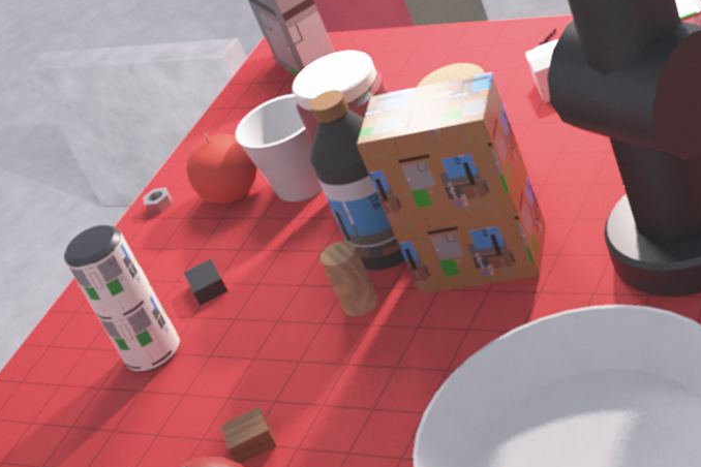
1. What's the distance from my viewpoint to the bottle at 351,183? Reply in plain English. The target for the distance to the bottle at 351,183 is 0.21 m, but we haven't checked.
Around 1.31 m.
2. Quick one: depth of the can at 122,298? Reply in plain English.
Maybe 1.318 m.
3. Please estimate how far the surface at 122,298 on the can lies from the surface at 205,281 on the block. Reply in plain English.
~0.12 m
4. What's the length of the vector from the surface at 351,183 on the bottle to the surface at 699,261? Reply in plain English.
Approximately 0.308 m.
